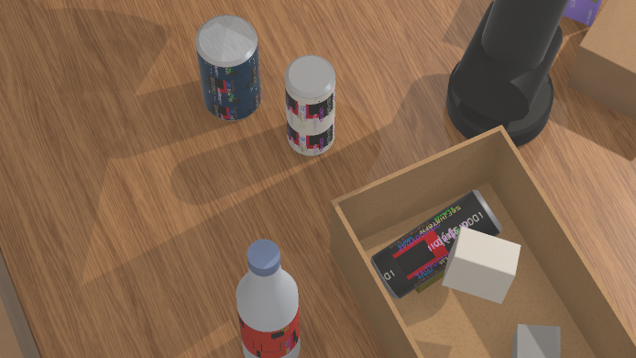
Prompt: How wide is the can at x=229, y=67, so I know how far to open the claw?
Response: About 0.06 m

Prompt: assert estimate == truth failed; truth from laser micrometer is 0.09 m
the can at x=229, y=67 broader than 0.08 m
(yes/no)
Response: Yes

